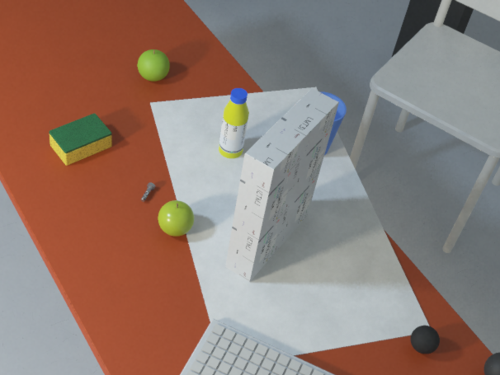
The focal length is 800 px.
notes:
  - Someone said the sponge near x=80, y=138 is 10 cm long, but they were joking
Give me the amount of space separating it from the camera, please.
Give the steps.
True size ≈ 10.8 cm
Endpoints: (54, 149), (107, 128)
Size in pixels = √((107 - 54)² + (149 - 128)²) = 57 px
Distance from the camera = focal length · true size / size in pixels = 800 · 10.8 / 57 = 151.6 cm
